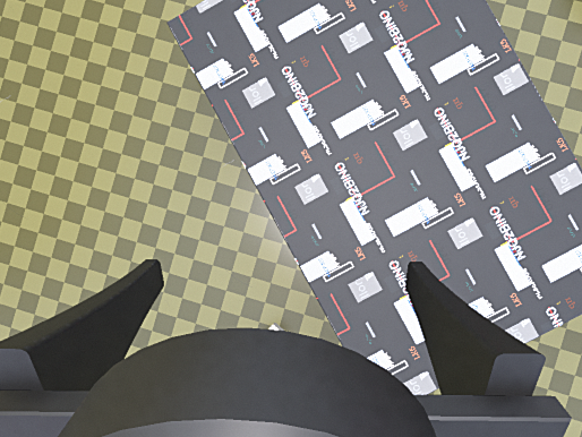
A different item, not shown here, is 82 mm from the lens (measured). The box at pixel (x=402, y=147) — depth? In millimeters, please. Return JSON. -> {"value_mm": 161}
